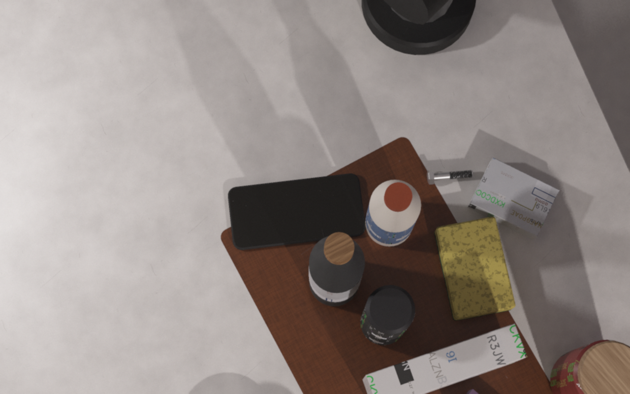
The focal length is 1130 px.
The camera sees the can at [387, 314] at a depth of 1199 millimeters.
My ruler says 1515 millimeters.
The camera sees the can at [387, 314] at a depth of 1515 millimeters.
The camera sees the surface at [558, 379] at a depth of 1602 millimeters.
